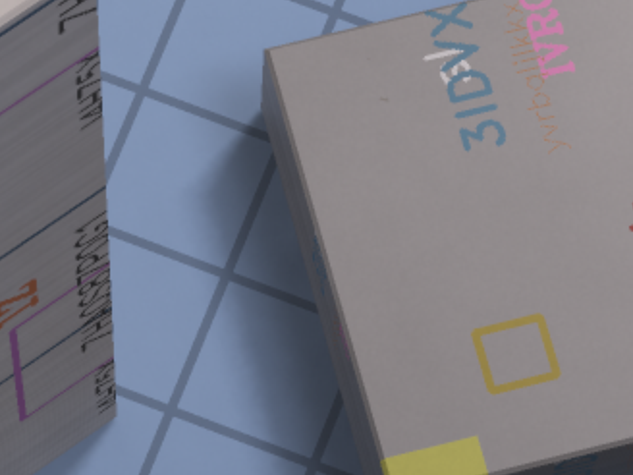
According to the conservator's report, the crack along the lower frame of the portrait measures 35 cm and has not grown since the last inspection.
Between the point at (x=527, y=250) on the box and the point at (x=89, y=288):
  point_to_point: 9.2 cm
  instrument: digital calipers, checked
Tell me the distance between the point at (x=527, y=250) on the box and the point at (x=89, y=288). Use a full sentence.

Going straight from the point at (x=527, y=250) on the box to the point at (x=89, y=288) covers 9.2 cm.

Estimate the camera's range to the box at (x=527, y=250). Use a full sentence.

In camera coordinates, the box at (x=527, y=250) has a depth of 72.8 cm.

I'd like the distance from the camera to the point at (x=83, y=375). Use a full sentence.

The point at (x=83, y=375) is at a depth of 71.1 cm.

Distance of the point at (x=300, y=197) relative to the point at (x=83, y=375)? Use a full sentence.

The distance from the point at (x=83, y=375) to the point at (x=300, y=197) is 5.5 cm.

